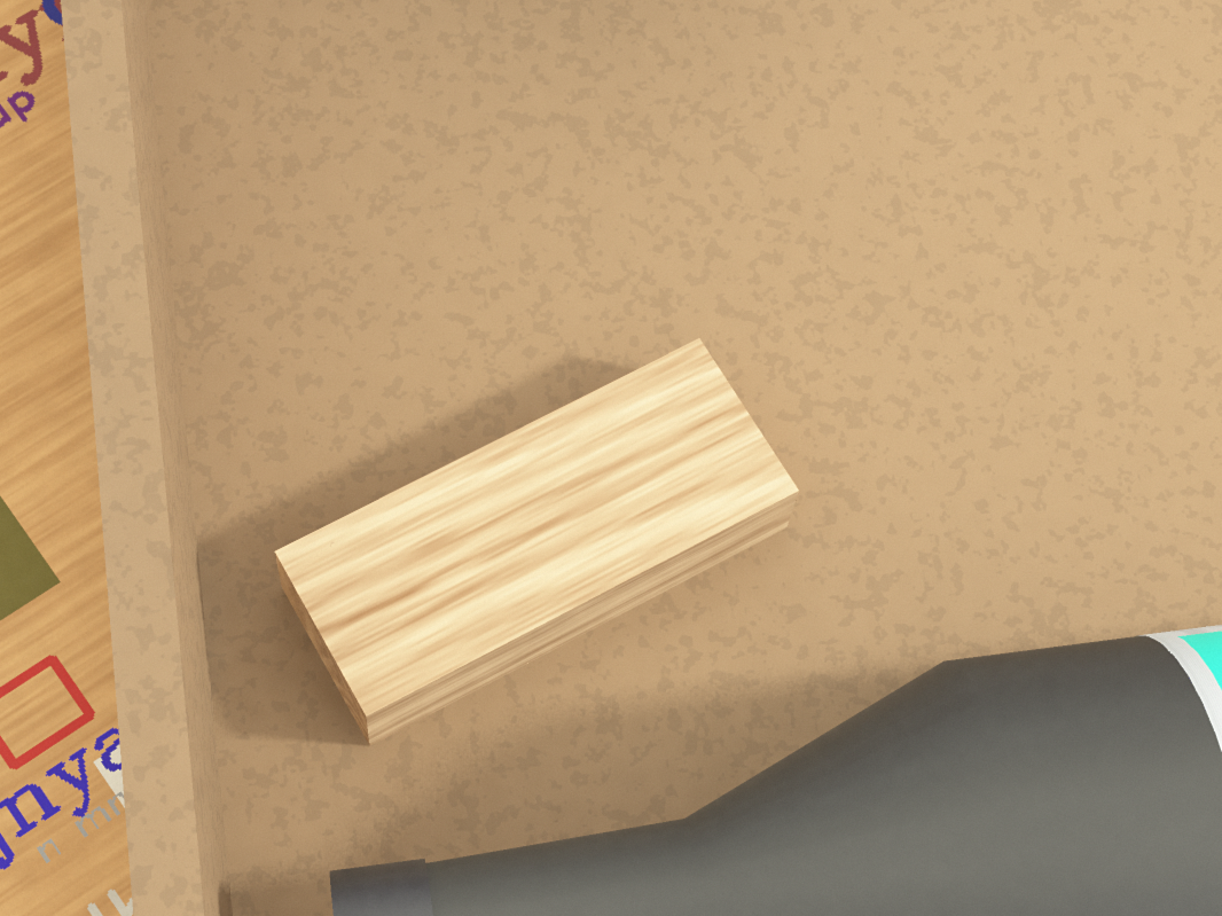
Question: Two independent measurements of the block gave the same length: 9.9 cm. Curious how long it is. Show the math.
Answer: Real span: about 9.9 cm (given)
There's nothing to calculate: the length is 9.9 cm.
